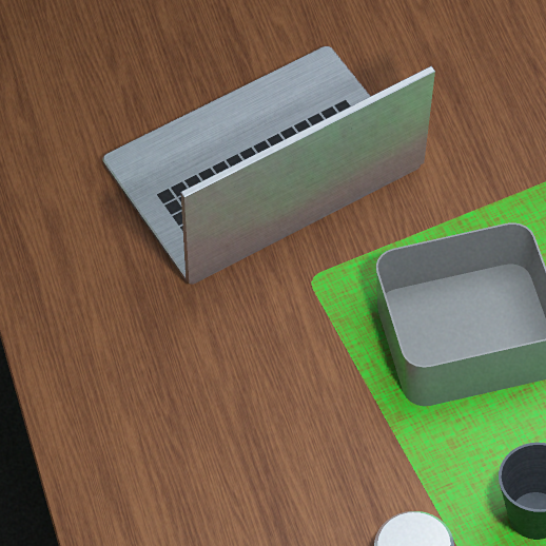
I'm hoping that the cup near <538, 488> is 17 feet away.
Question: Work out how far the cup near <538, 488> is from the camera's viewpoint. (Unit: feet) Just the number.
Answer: 8.4

